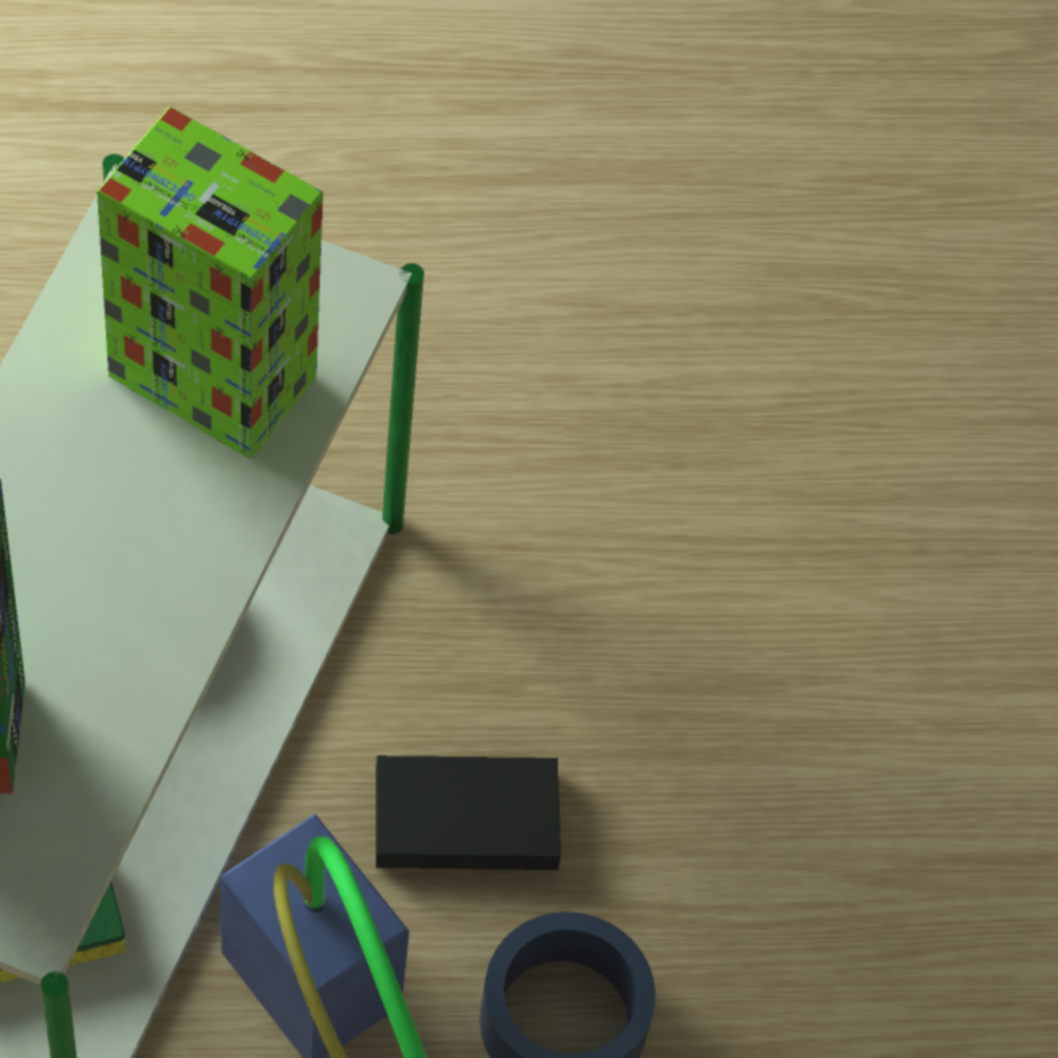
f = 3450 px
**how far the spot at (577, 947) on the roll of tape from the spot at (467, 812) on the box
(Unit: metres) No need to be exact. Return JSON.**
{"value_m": 0.1}

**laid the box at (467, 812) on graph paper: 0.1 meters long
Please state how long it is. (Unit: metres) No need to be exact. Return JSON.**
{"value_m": 0.1}

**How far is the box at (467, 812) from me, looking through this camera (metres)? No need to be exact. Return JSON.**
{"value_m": 1.9}

